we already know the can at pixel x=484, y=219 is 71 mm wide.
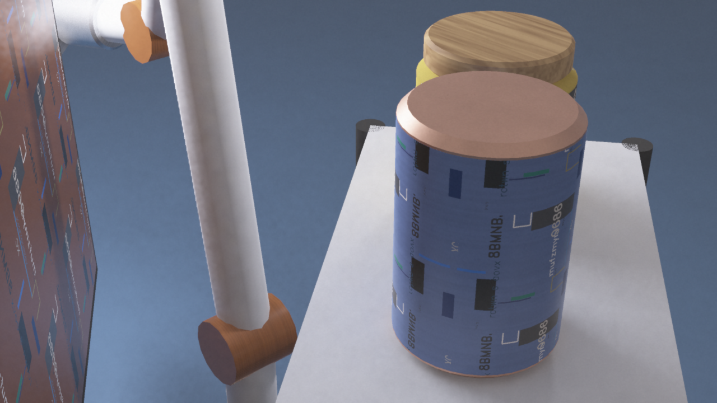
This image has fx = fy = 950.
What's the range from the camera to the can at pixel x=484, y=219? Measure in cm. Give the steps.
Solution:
True size ≈ 7.1 cm (from the question)
Opposite edges: (394, 212), (572, 236)
Apparent size = sqrt((572 - 394)^2 + (236 - 212)^2) = 180 px
Distance = focal length * true size / apparent size = 950 * 7.1 / 180 = 37.5 cm
